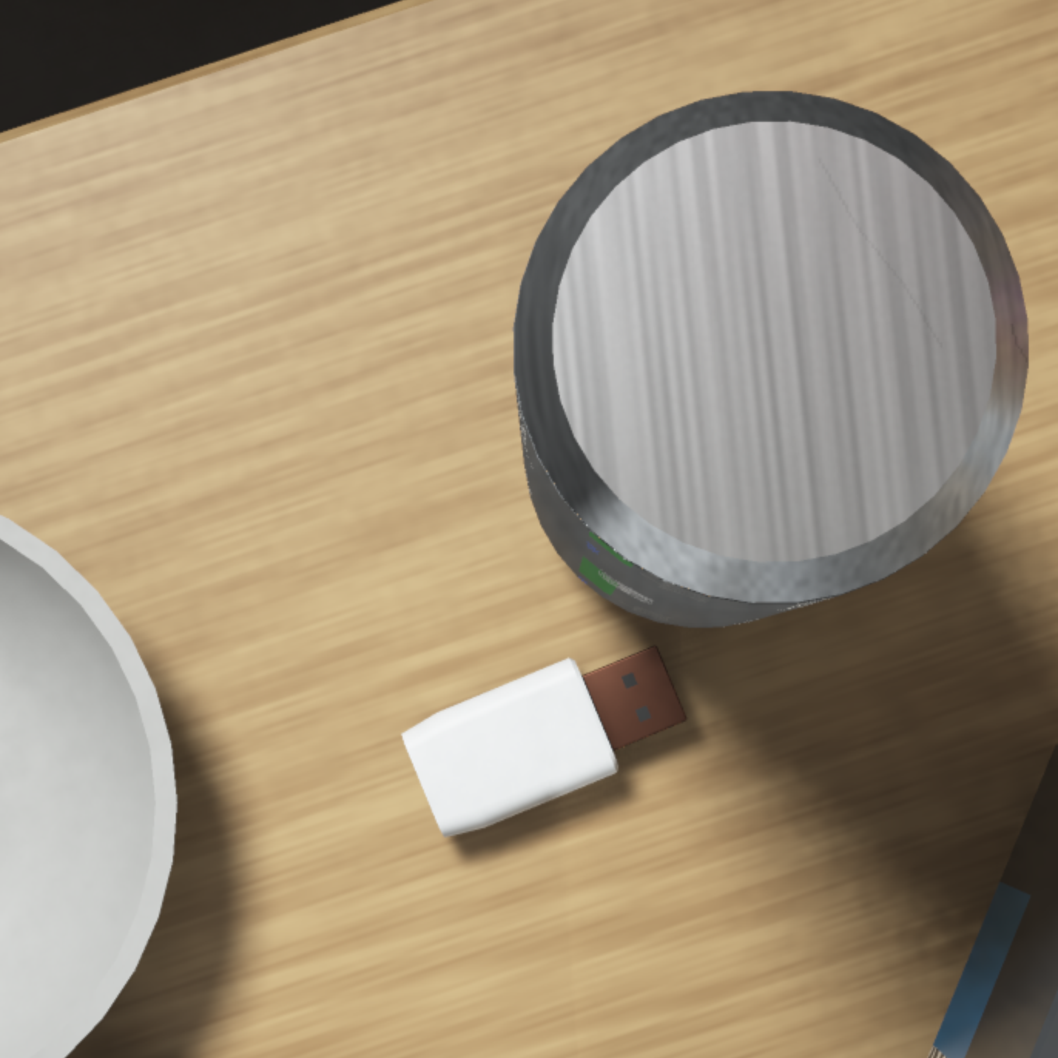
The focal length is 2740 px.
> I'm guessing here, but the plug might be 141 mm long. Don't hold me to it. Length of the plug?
around 39 mm
